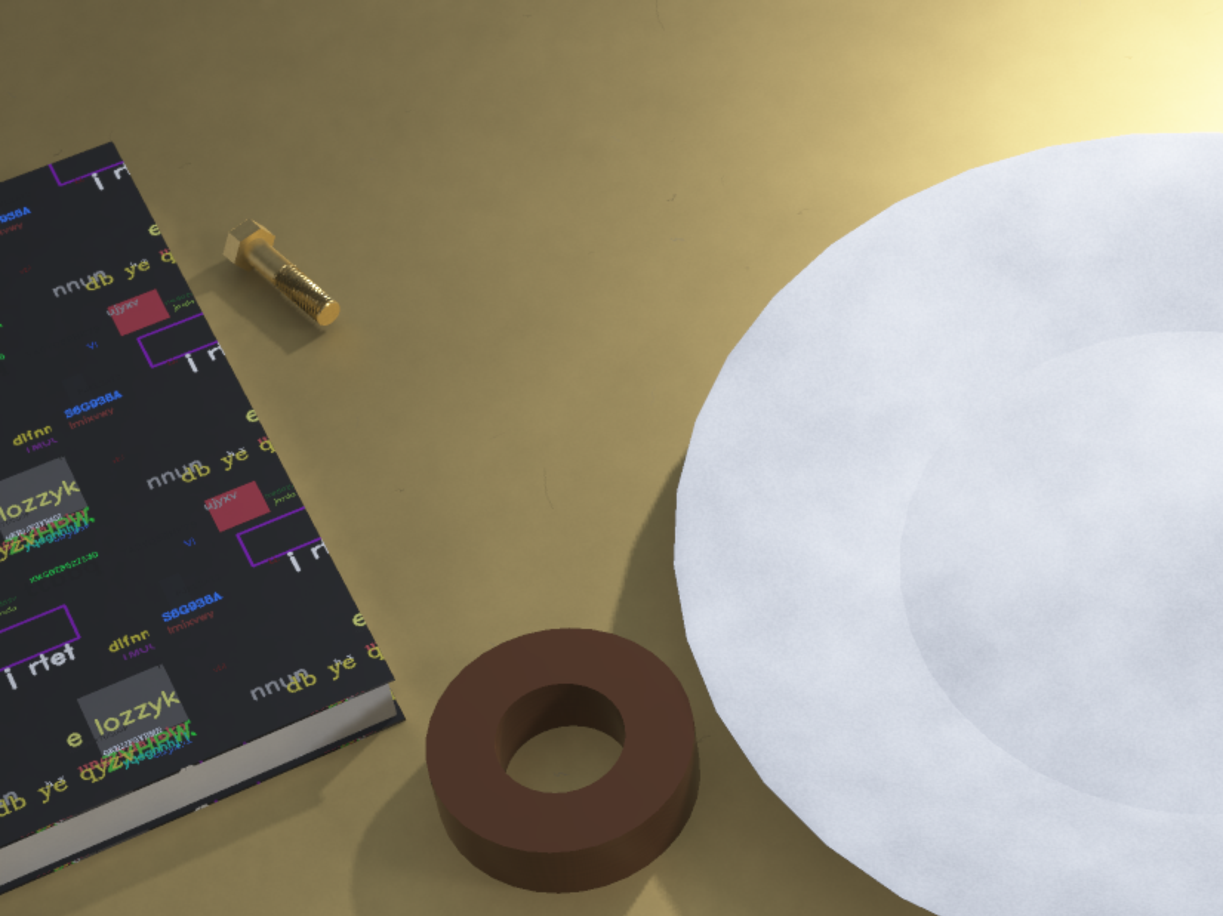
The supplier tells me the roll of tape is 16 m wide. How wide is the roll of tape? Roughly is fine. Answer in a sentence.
16 m can't be right. It looks like about 0.06 m.
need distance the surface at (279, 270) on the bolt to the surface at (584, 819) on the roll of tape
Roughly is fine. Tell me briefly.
0.21 m or so.
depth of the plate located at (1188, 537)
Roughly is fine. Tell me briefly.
Roughly 0.84 m from the viewpoint.
